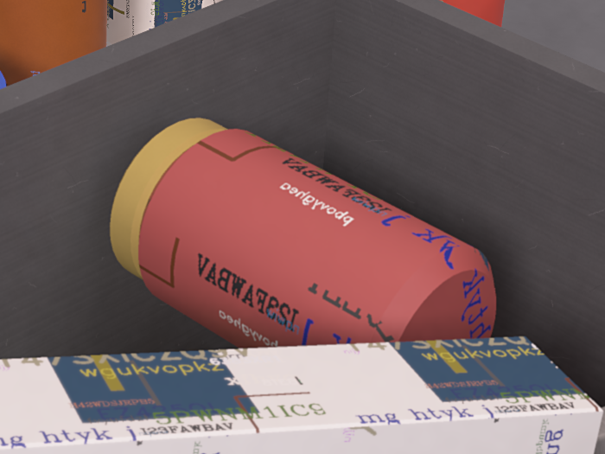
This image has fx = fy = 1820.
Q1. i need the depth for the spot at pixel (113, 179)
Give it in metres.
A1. 0.669 metres

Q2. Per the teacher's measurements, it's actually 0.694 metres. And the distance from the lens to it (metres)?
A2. 0.694 metres

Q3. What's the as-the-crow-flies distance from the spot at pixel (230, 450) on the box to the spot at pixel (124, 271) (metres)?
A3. 0.247 metres

